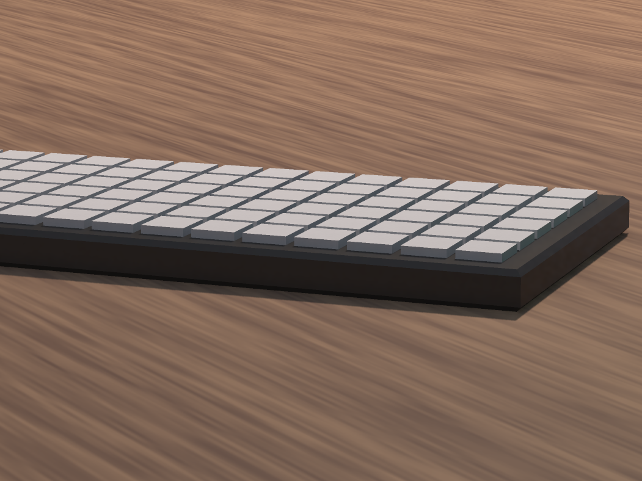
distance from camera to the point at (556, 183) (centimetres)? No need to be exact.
That's 99 cm.

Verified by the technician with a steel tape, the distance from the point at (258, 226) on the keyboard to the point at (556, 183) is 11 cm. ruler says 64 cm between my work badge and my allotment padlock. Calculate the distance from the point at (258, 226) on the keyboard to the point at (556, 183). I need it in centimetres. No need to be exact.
I'll go with the given 11 cm.

